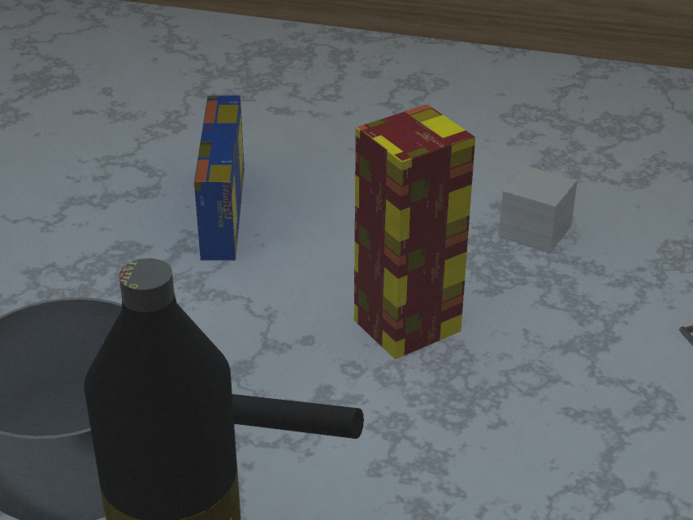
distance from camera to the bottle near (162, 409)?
about 696 mm

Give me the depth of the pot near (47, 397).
about 1056 mm

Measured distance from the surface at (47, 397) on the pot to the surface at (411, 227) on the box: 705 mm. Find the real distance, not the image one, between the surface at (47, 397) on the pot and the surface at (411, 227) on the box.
705 mm

